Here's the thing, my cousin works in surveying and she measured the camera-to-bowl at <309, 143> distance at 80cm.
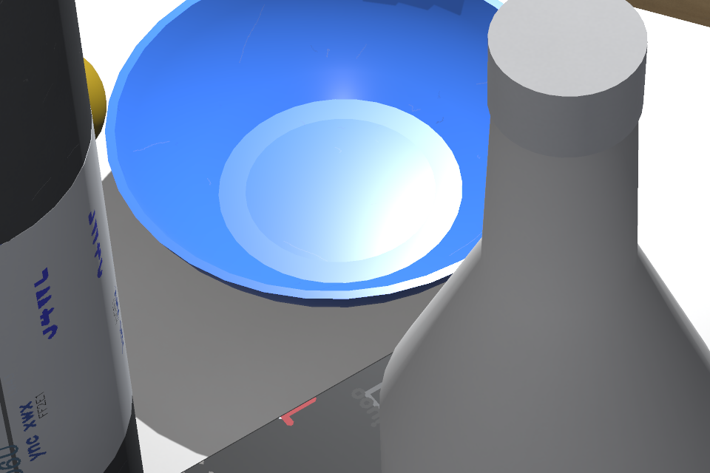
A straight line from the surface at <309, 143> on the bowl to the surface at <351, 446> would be 13cm long.
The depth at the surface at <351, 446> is 69cm.
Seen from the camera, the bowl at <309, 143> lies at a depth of 80cm.
